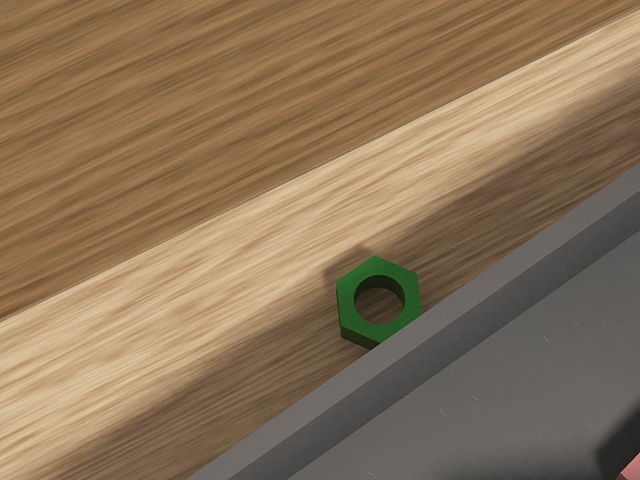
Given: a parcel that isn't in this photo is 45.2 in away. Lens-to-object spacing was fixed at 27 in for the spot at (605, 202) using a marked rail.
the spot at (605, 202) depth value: 27 in
